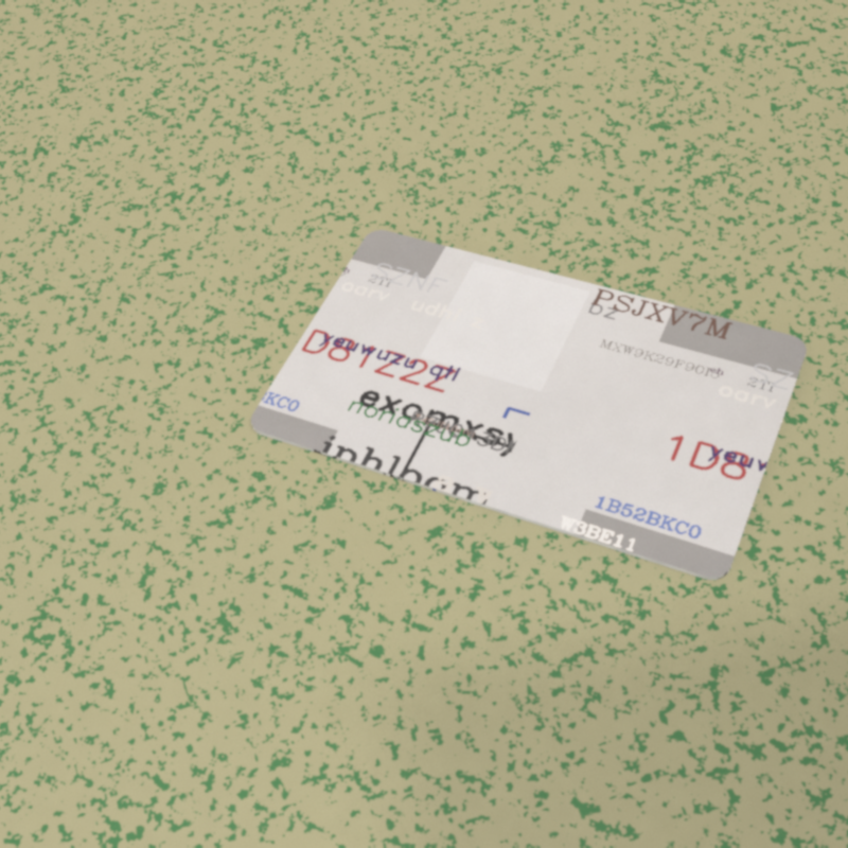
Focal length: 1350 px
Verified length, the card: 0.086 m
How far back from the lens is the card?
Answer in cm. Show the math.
Actual size = 8.6 cm (as stated)
Edge pixels: (315, 316), (767, 463)
Size in the image = √((767 - 315)² + (463 - 316)²) = 475 px
Distance = focal length × actual size / size in the image = 1350 × 8.6 / 475 = 24.4 cm
